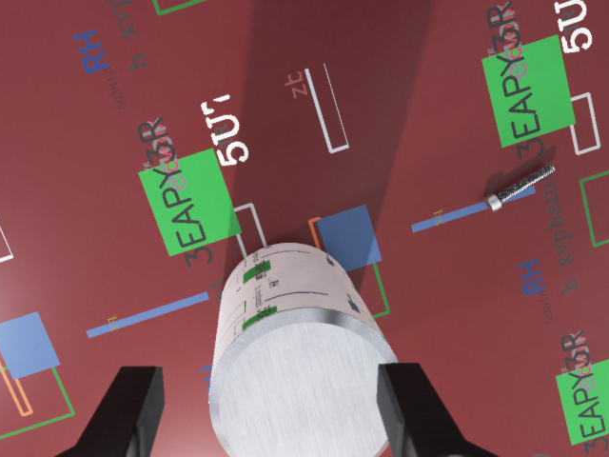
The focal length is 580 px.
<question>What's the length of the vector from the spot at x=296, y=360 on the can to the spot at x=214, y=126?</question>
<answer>about 5.5 in</answer>
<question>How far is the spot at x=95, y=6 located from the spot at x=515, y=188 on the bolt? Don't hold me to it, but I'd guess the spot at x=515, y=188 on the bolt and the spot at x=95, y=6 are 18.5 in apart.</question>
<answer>about 9.2 in</answer>
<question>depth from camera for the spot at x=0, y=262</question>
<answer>about 11.9 in</answer>
